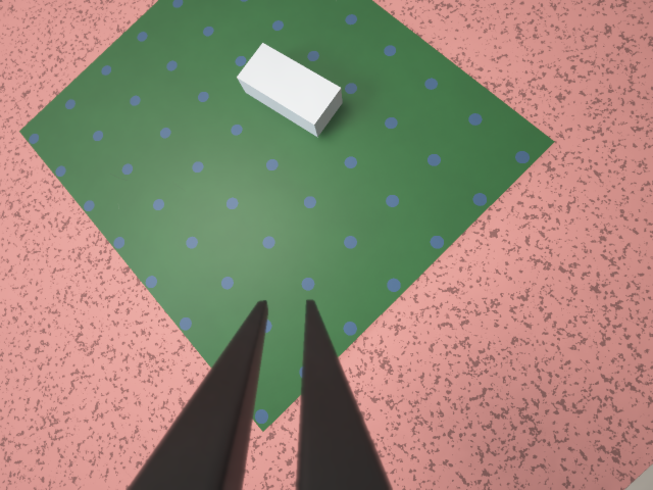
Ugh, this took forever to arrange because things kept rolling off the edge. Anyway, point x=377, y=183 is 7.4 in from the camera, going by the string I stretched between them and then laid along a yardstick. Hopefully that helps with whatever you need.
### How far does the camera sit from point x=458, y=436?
6.5 in

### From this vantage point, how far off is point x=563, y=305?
6.6 in

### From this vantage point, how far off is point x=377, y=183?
7.4 in

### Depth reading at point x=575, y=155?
7 in

